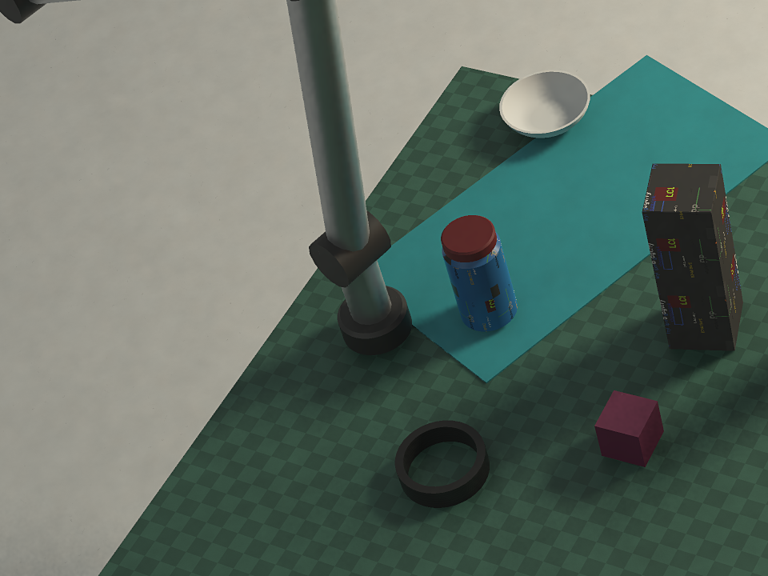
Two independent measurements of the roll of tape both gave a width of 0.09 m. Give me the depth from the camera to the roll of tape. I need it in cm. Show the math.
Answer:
True span ≈ 9.0 cm (as stated)
Opposite edges: (399, 477), (486, 450)
Apparent span = √((486 − 399)² + (477 − 450)²) = 91 px
Focal length ≈ 2300 px
Depth = focal length × true span / apparent span = 2300 × 9.0 / 91 = 227.5 cm
